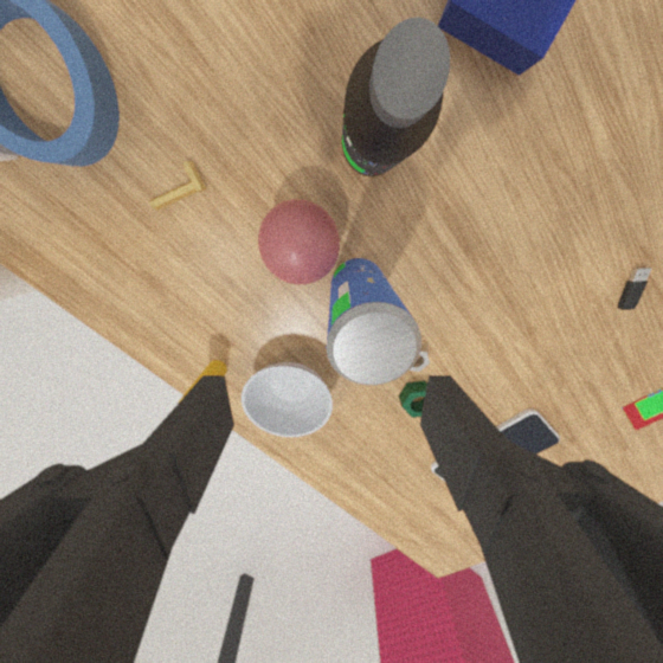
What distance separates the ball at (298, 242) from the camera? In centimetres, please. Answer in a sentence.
Along the camera's viewing axis, the ball at (298, 242) is 18.1 cm out.
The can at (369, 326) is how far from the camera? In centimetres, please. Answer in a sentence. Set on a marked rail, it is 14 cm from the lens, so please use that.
Relative to the camera, the can at (369, 326) sits at a depth of 14 cm.
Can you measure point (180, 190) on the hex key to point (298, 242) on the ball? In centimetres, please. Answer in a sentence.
The segment joining point (180, 190) on the hex key and point (298, 242) on the ball has a length of 13.2 cm.
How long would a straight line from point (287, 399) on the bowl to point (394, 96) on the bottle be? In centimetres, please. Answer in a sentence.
The 3D distance between point (287, 399) on the bowl and point (394, 96) on the bottle comes to 30.8 cm.
